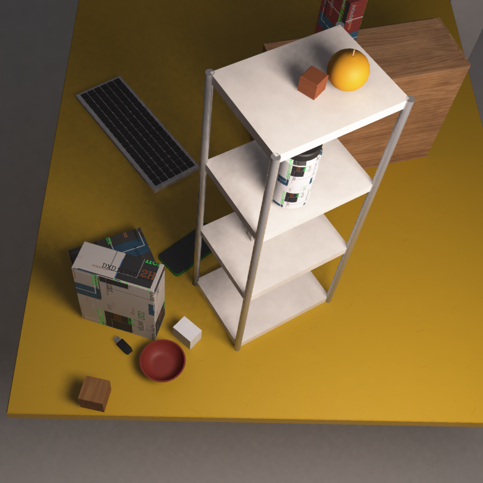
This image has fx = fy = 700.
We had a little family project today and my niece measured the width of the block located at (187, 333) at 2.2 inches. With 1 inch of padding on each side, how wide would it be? 4.2 inches
